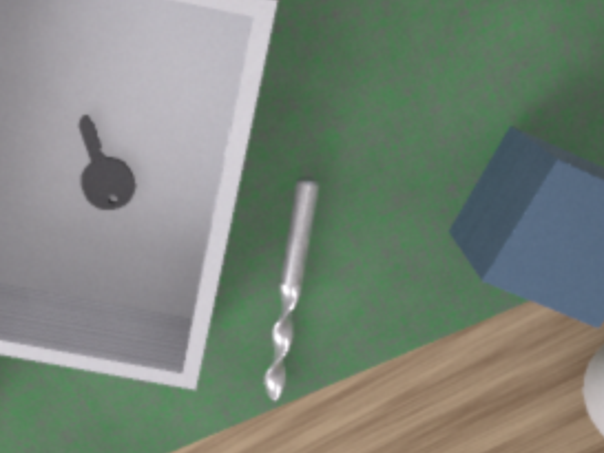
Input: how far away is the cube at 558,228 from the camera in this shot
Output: 26.6 cm
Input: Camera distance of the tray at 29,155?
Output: 29.1 cm
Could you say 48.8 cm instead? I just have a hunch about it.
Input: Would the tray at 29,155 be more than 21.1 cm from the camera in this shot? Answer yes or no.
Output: Yes
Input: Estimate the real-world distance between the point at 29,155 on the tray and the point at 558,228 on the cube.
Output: 20.9 cm
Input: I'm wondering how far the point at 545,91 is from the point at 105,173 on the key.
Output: 18.2 cm
